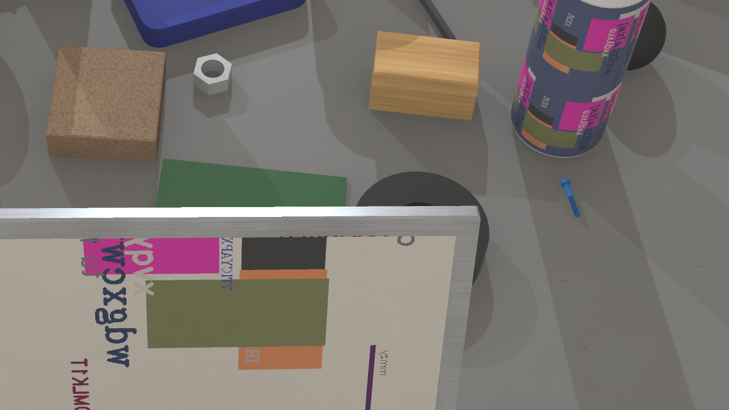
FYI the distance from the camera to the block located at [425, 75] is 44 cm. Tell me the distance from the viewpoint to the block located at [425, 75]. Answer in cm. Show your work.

Depth = 44.0 cm (as stated)
There's nothing to calculate: the depth is 44.0 cm.
